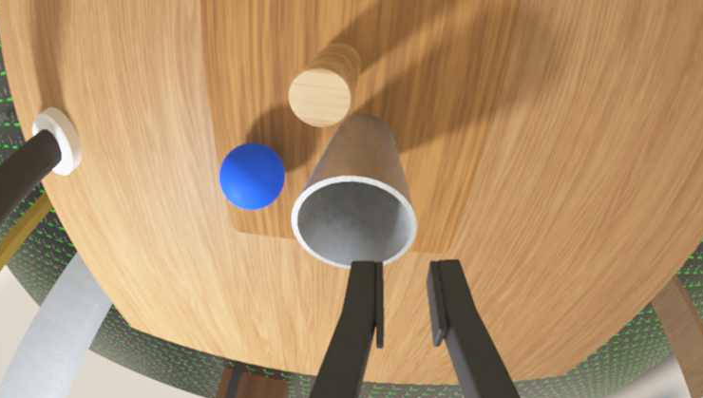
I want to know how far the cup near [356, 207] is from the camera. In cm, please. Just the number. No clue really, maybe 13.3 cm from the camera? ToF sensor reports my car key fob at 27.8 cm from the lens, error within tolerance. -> 23.4
